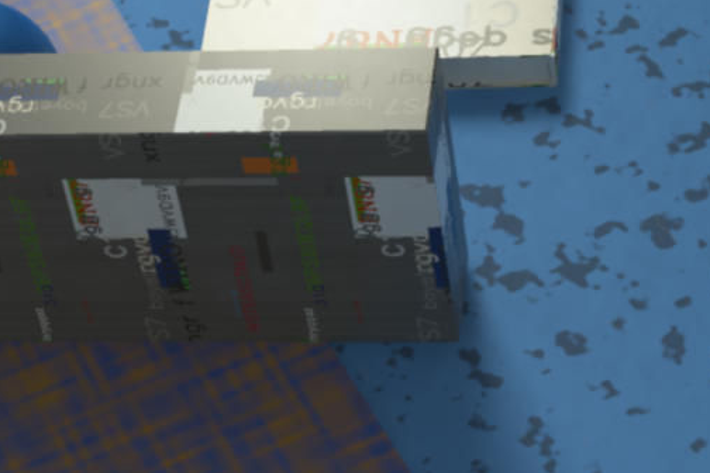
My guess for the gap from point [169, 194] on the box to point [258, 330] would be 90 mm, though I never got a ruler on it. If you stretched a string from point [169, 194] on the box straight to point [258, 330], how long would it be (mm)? 66 mm
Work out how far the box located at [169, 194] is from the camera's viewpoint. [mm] 976 mm
